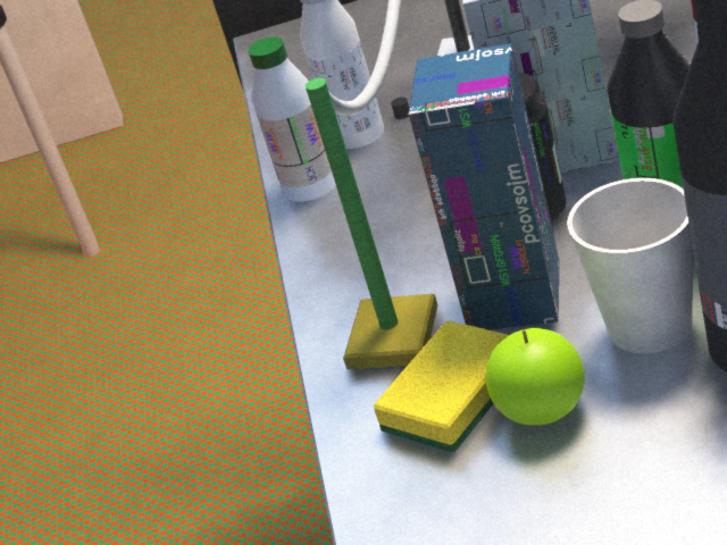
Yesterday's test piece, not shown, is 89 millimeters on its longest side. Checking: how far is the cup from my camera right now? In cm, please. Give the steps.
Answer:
True span ≈ 11.9 cm
Edge pixels: (621, 181), (648, 352)
Span in pixels = sqrt((648 - 621)^2 + (352 - 181)^2) = 173 px
Focal length ≈ 1580 px
Distance from the camera = focal length * true span / span in pixels = 1580 * 11.9 / 173 = 108.7 cm
